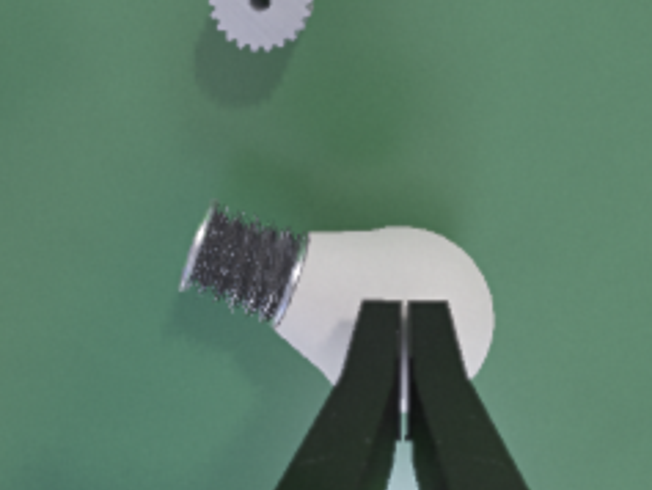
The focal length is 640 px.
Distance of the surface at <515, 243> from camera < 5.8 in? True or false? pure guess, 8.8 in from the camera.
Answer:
false
